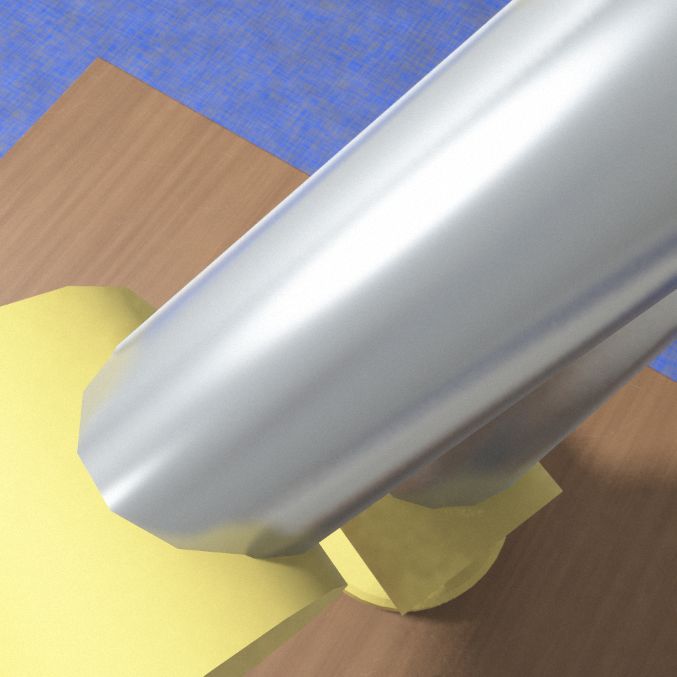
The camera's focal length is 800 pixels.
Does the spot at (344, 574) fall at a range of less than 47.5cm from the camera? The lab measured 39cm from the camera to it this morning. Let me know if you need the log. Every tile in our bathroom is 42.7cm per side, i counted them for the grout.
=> yes
